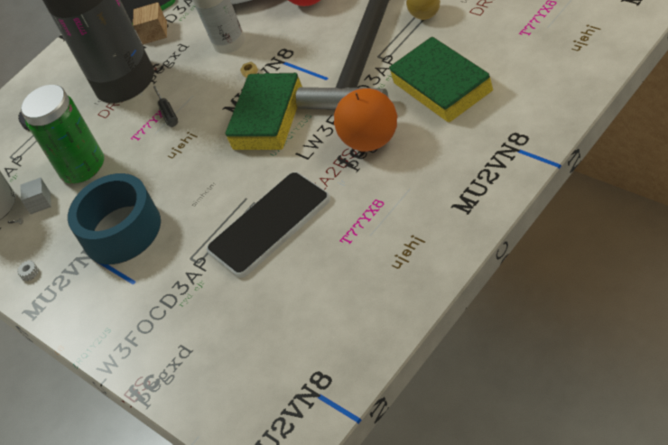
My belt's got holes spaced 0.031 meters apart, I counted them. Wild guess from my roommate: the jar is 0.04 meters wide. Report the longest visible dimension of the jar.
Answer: ~0.13 meters
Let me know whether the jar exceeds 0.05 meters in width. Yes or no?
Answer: Yes
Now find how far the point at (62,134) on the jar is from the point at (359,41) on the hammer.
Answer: ~0.38 meters
